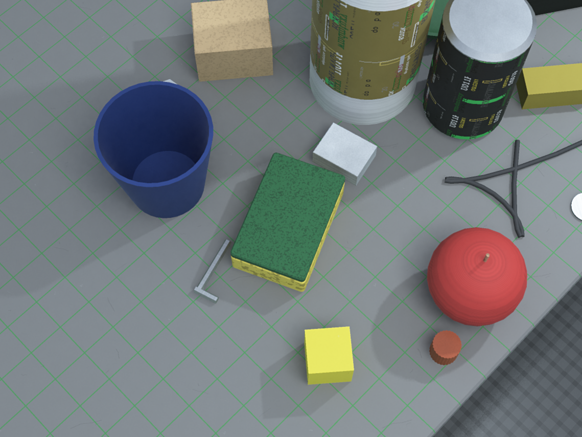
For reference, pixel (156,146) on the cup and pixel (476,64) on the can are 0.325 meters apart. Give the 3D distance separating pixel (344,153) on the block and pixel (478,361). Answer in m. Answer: It comes to 0.237 meters.
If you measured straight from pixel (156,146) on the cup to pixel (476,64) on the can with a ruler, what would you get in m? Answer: According to the information above, 0.325 meters.
